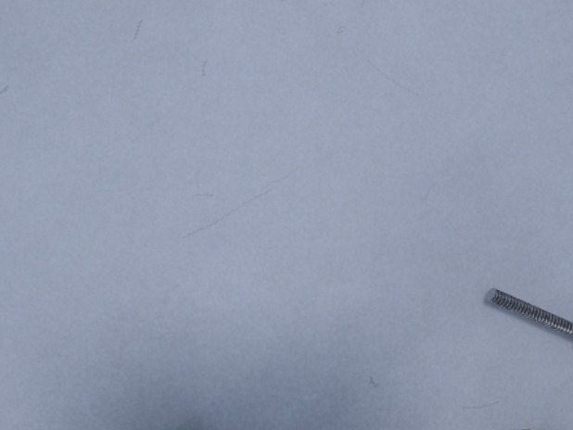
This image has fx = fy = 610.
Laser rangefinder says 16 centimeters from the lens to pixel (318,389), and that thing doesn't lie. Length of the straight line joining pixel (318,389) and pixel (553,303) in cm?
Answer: About 6.7 centimeters.
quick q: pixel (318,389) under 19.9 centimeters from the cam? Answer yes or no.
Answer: Yes.
